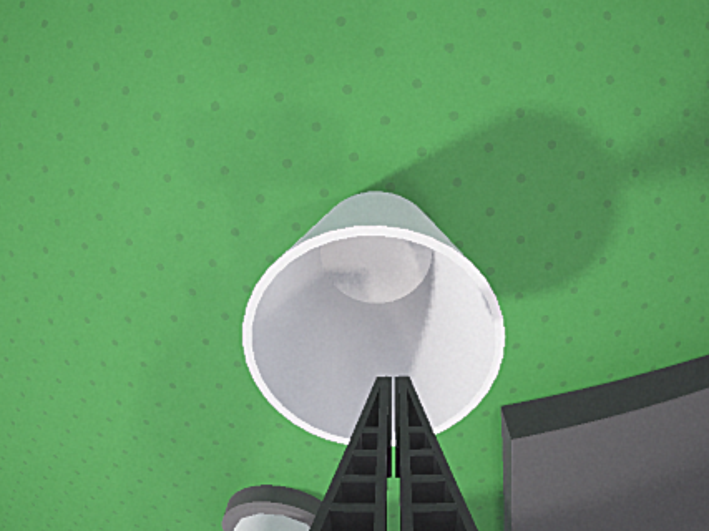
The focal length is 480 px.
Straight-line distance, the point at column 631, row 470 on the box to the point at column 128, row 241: 35.3 centimeters.
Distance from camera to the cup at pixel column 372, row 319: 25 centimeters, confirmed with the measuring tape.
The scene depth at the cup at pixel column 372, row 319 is 25 centimeters.
